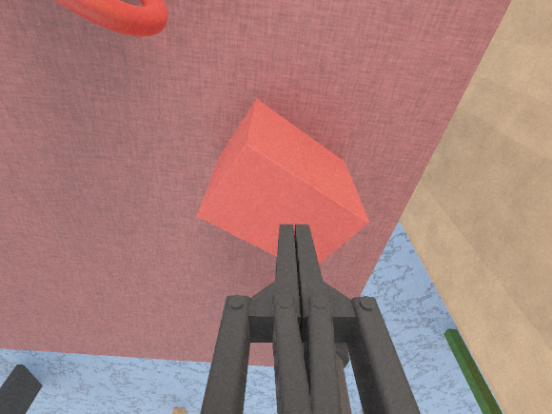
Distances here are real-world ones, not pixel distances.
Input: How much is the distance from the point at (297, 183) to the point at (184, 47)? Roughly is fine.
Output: 11 cm.
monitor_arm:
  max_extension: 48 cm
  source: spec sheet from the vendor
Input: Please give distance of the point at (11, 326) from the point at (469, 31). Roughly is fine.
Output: 57 cm.
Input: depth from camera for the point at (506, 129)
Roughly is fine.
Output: 49 cm.
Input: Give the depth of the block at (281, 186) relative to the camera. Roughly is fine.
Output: 15 cm.
